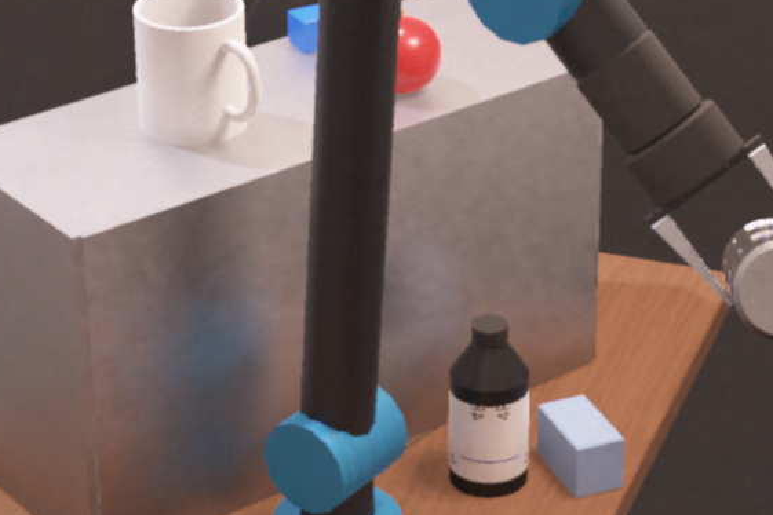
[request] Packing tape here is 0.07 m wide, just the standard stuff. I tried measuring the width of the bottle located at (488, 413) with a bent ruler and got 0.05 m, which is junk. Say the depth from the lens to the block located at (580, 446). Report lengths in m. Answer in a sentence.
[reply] The block located at (580, 446) has a depth from the camera of 2.29 m.
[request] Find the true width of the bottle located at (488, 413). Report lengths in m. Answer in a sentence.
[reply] In reality, the bottle located at (488, 413) is 0.06 m wide.
